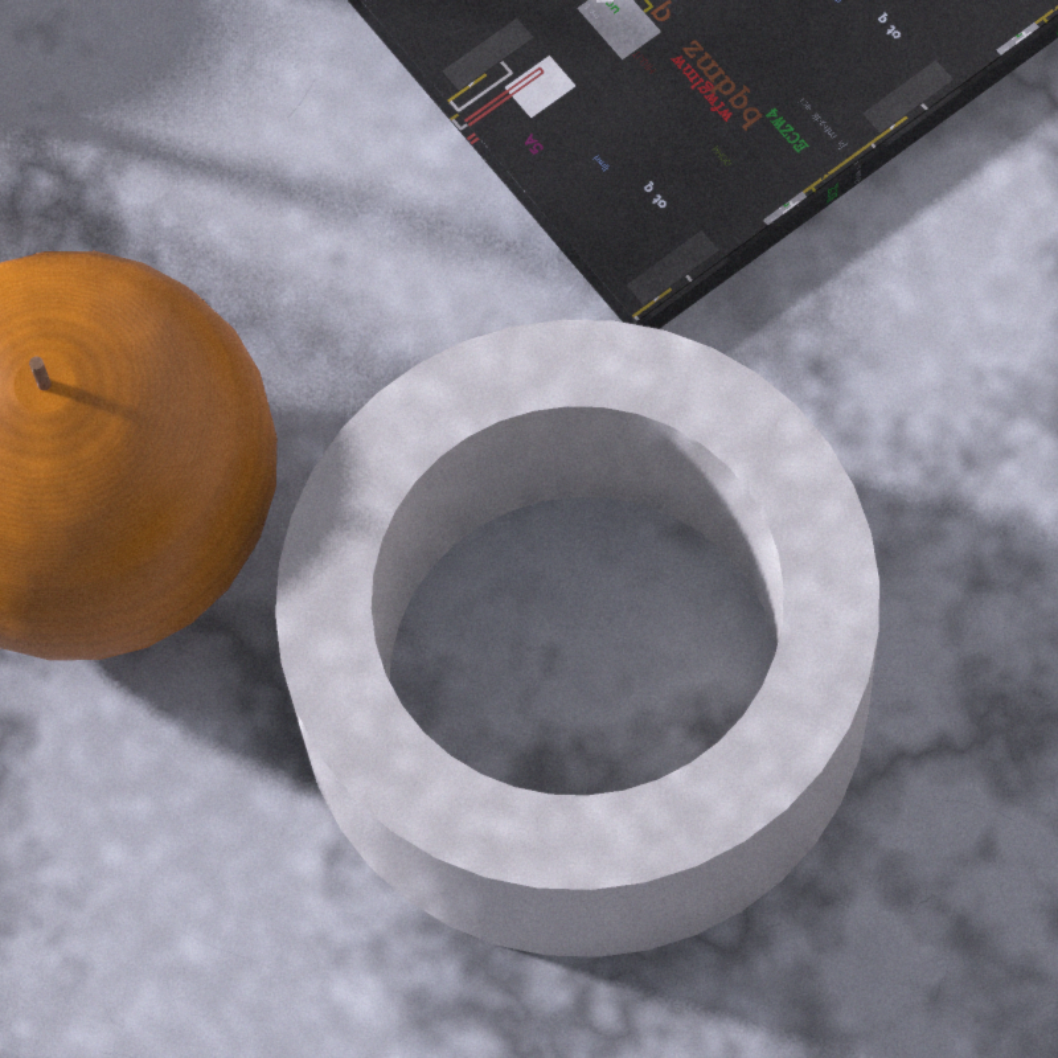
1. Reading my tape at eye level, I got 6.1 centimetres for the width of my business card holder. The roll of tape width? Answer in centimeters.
11 centimetres
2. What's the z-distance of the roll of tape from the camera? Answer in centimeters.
81 centimetres
